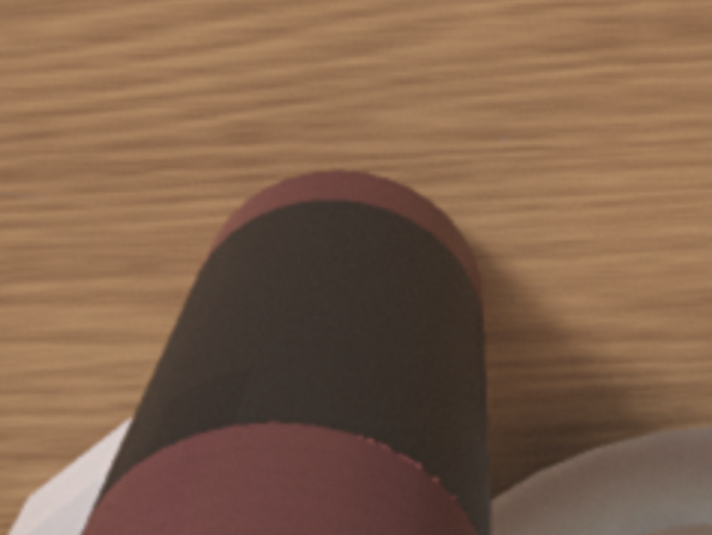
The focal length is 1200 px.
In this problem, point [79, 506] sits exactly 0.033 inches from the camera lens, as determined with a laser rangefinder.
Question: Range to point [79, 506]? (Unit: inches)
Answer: I think there's been a mix-up: it looks like 10.2 inches, not 0.033 inches.

